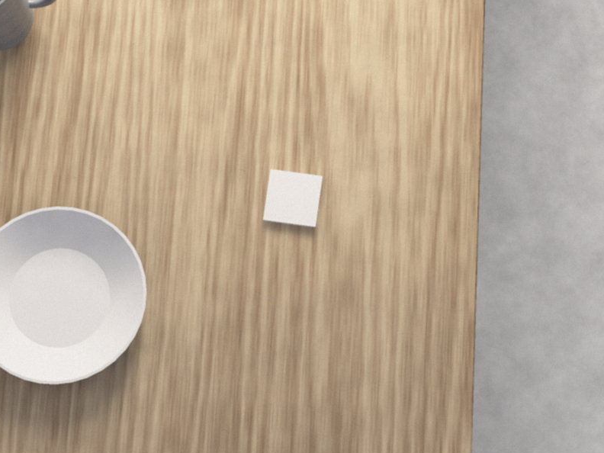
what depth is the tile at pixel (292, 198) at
Around 1.62 m
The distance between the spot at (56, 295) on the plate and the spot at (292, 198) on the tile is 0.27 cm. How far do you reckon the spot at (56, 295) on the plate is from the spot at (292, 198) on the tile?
It looks closer to 0.27 m, so I'd double-check that 0.27 cm.
